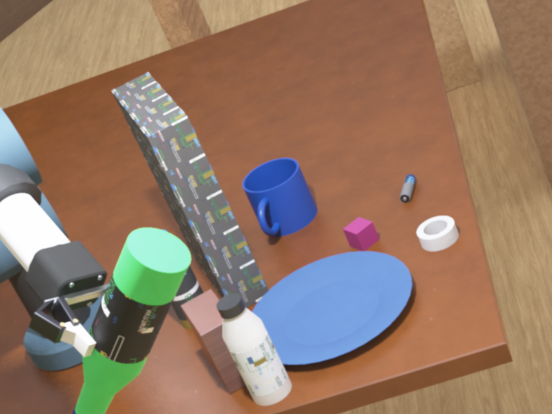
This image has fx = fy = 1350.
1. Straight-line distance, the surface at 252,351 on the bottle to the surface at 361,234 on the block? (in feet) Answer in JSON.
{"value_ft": 1}
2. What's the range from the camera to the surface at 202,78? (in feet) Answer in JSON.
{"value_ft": 8}
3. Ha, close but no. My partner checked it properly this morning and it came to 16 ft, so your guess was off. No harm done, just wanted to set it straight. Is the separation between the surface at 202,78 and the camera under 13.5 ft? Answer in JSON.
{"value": false}
